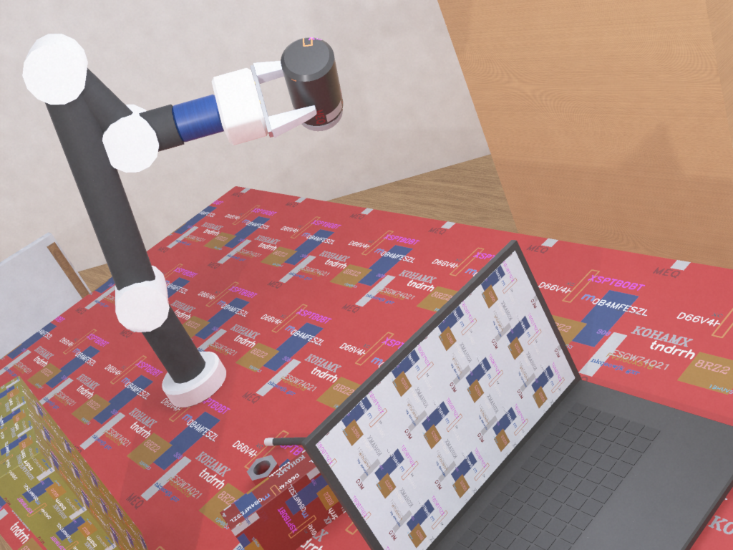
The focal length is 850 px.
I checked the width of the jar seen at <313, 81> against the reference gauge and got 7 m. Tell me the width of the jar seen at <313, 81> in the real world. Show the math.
7 m can't be right, so I'll go by the picture.
Distance ≈ 117.8 cm
Edges: (288, 89), (338, 79)
Size in the image = √((338 − 288)² + (89 − 79)²) = 51 px
Actual size = distance × size in the image / focal length = 117.8 × 51 / 850 = 7.1 cm
